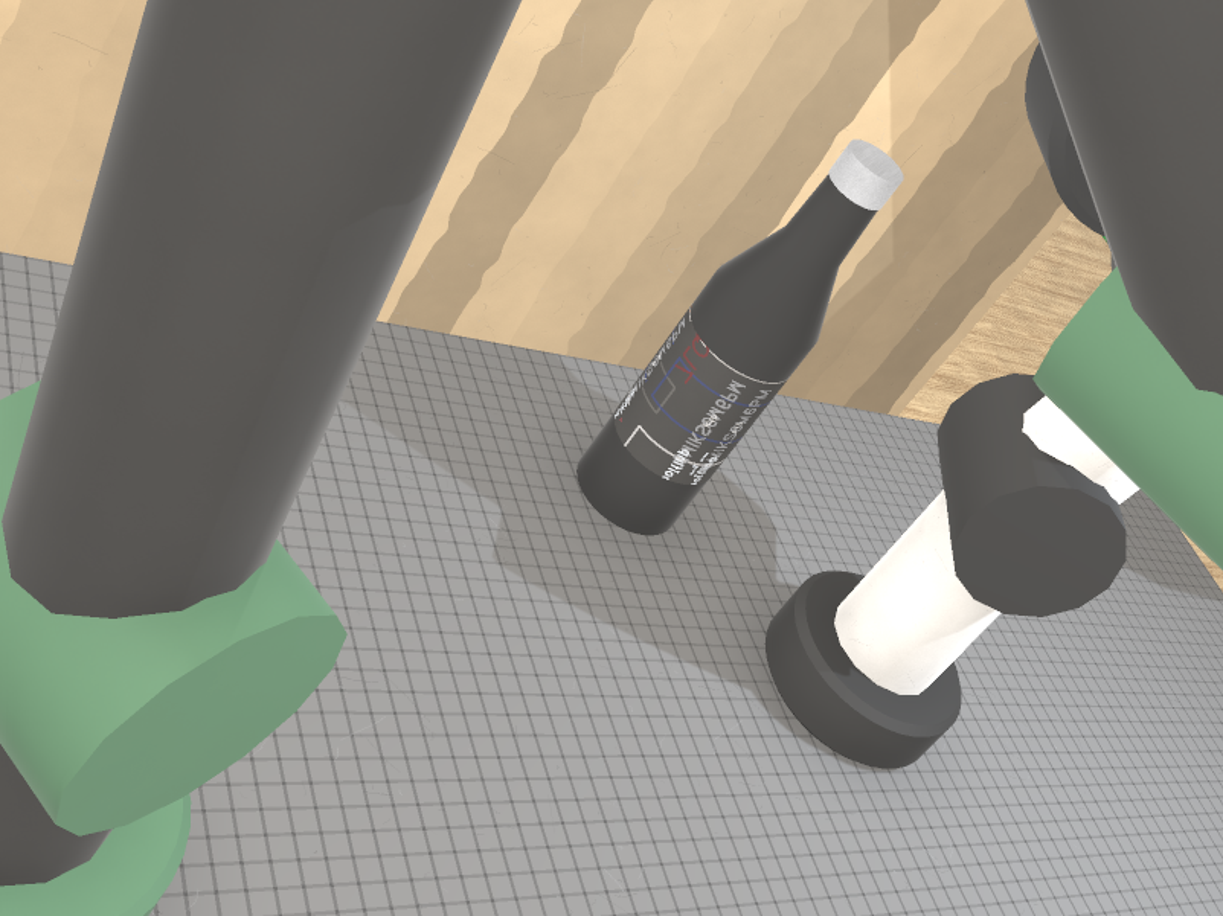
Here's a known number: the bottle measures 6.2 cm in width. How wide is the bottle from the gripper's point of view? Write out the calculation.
True size: about 6.2 cm, as given
So the width is 6.2 cm.
